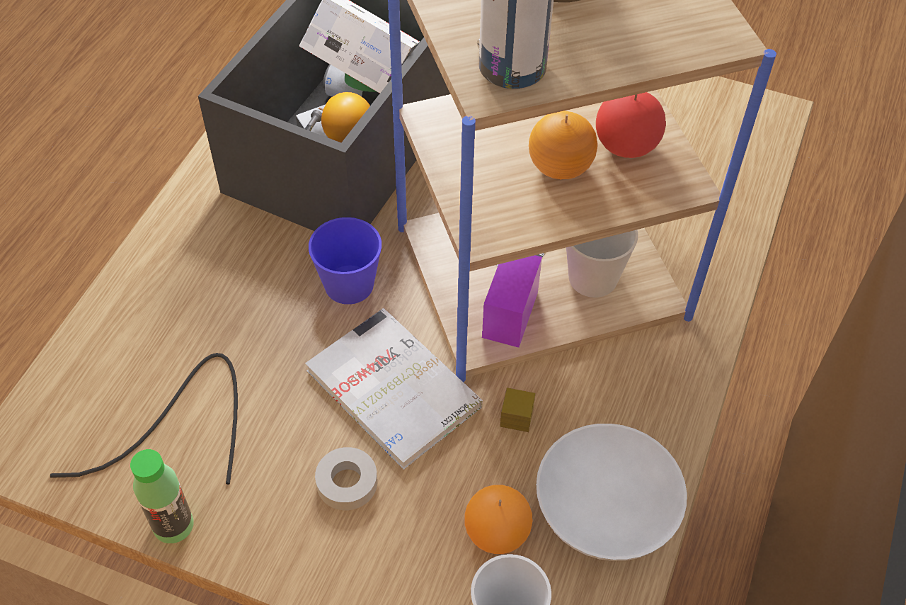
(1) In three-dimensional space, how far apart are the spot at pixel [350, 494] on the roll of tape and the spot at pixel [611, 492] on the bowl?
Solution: 27.9 cm
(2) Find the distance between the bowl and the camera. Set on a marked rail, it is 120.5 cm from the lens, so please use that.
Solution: 120.5 cm
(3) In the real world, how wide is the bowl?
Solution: 15.6 cm
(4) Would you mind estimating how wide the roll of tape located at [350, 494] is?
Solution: 6.6 cm
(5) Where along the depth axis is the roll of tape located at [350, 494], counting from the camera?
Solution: 118.4 cm
